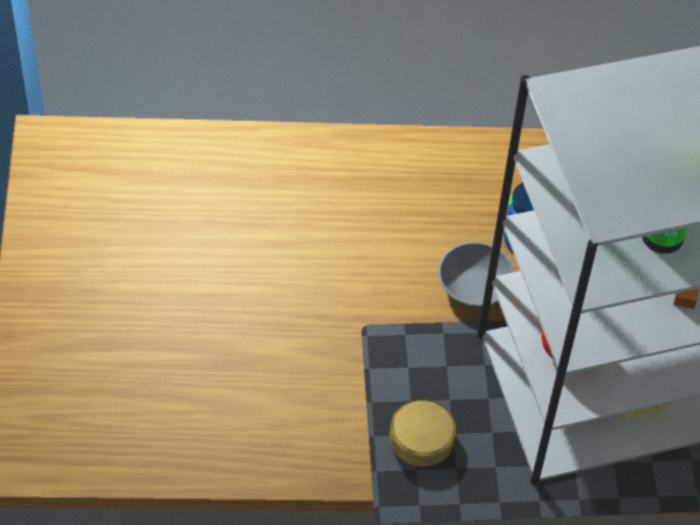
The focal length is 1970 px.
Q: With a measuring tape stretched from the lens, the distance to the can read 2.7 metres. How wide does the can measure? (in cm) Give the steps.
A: Distance = 270.0 cm (from the question)
Opposite edges: (390, 433), (455, 433)
Size in pixels = 455 - 390 = 65 px
Physical size = distance · size in pixels / focal length = 270.0 · 65 / 1970 = 8.9 cm
